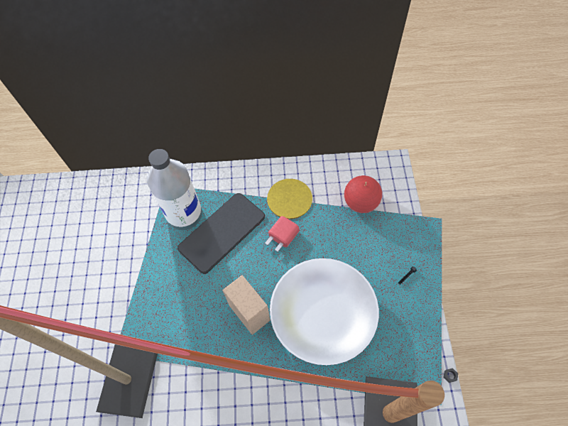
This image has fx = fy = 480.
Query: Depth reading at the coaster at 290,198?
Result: 912 mm
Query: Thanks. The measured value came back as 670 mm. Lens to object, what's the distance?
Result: 670 mm
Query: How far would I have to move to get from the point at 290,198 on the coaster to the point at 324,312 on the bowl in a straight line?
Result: 167 mm
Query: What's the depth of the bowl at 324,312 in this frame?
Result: 595 mm
